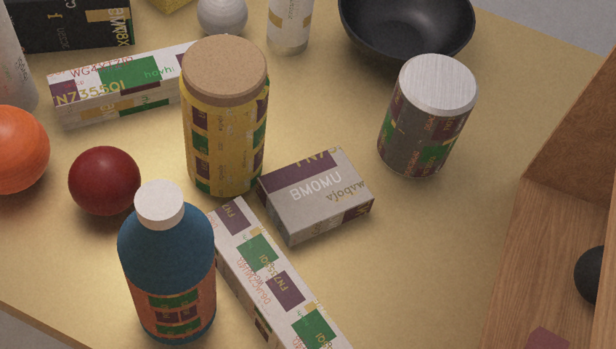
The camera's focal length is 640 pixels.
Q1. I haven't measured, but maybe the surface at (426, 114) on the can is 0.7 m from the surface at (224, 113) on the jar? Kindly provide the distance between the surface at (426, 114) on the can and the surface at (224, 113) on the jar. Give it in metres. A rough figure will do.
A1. 0.18 m

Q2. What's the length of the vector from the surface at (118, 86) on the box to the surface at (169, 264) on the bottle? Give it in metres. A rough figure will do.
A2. 0.27 m

